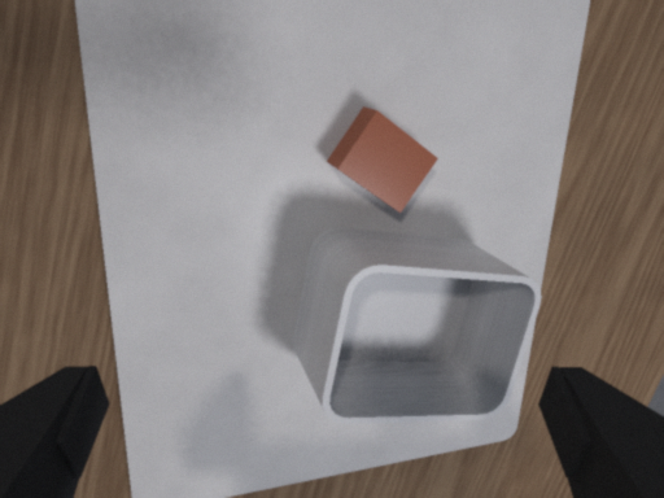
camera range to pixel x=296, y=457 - 0.317 m.
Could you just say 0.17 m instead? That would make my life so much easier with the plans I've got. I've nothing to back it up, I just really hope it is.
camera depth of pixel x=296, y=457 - 0.317 m.
